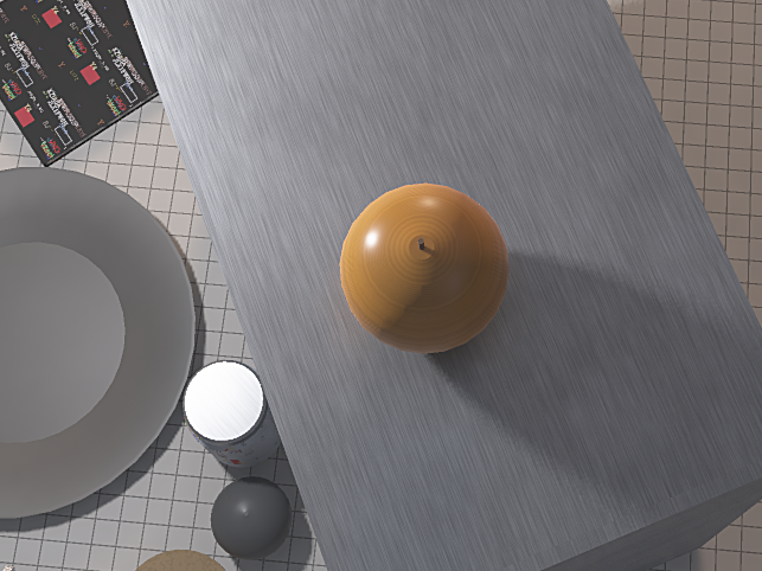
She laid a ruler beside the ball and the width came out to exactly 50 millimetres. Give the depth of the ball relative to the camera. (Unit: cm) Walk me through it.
True size = 5.0 cm (as stated)
Opposite edges: (222, 547), (280, 489)
Apparent size = √((280 - 222)² + (547 - 489)²) = 82 px
Focal length ≈ 1650 px
Depth = focal length · true size / apparent size = 1650 · 5.0 / 82 = 100.6 cm
